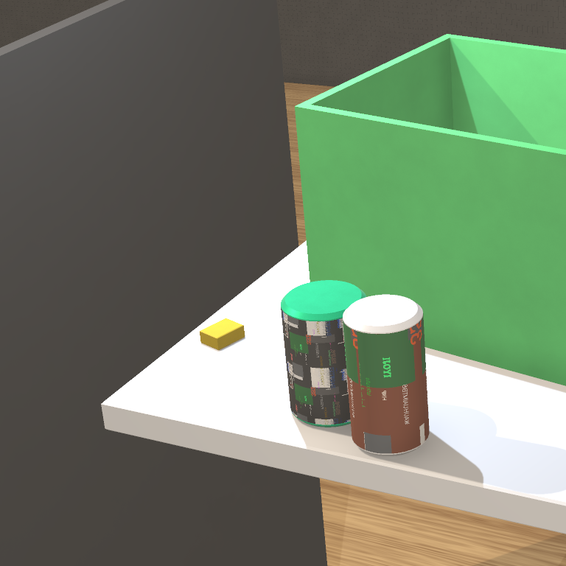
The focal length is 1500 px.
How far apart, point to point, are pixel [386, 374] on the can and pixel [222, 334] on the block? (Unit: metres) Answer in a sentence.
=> I'd say 0.28 m.
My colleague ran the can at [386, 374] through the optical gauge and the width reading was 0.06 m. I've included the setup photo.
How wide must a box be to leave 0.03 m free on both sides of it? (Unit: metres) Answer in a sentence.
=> That would be 0.12 m.
